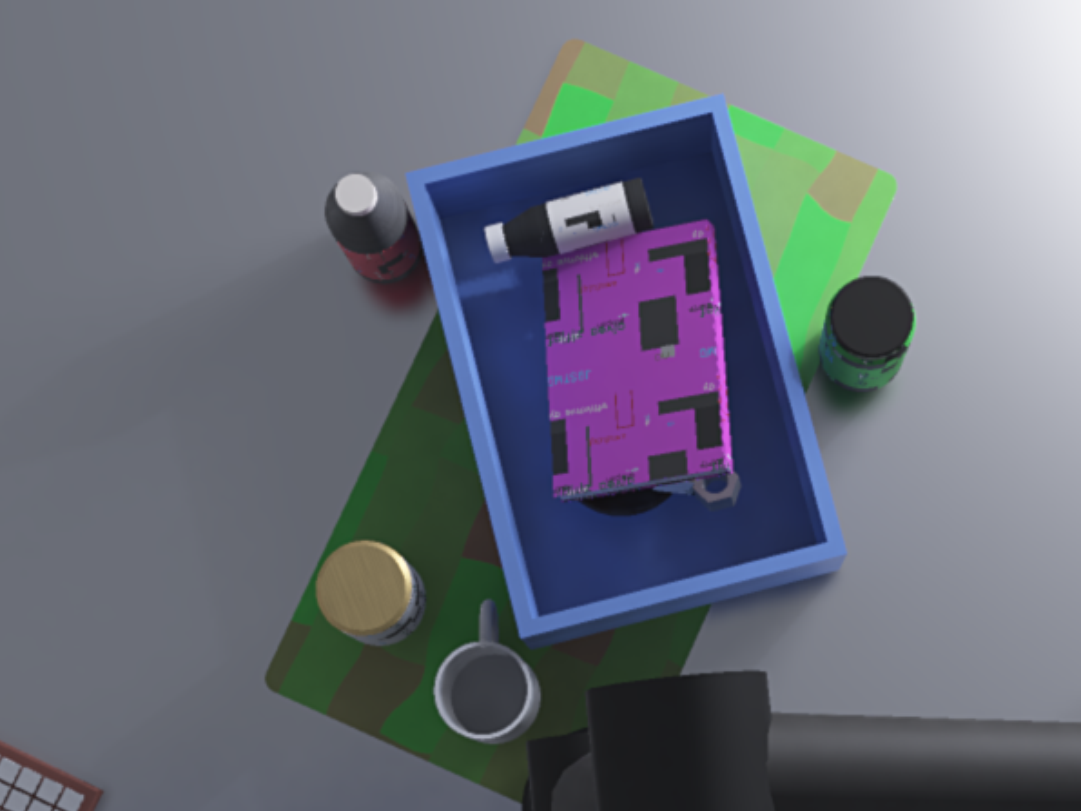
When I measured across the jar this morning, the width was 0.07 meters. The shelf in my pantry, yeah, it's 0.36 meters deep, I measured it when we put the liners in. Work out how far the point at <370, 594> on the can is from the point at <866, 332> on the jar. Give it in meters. It comes to 0.45 meters.
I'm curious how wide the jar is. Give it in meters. 0.07 meters
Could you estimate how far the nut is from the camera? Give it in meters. 2.07 meters from the camera.
